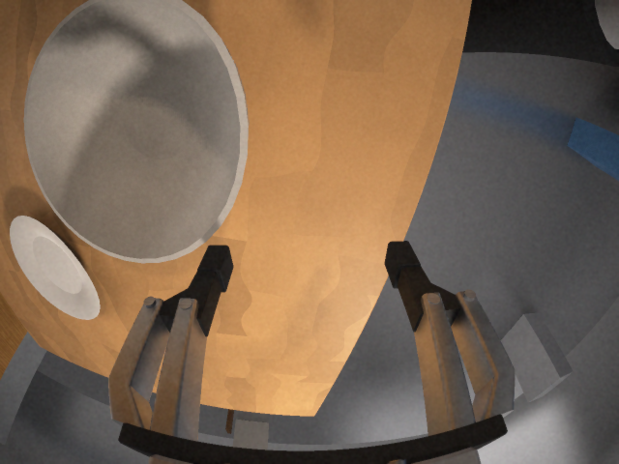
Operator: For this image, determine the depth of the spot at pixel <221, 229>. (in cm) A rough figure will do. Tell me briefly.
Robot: Close to 18 centimeters.
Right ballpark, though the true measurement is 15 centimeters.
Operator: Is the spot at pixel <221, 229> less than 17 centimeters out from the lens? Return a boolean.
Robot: true
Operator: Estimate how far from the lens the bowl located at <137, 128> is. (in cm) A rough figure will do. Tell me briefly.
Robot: Depth: 11 centimeters.
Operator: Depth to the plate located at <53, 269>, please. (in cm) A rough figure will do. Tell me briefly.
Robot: 16 centimeters.
